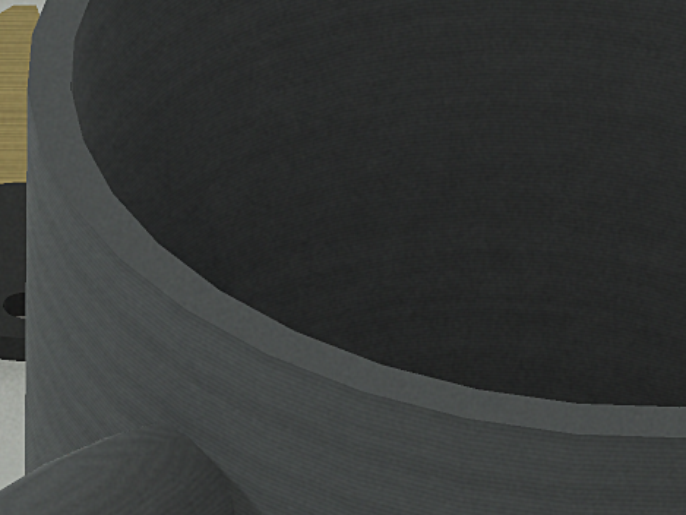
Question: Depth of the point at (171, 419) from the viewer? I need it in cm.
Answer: 26

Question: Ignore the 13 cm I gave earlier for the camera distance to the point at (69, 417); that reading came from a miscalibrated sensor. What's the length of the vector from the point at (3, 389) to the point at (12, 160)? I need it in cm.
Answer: 3

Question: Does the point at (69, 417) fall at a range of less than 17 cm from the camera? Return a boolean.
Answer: False

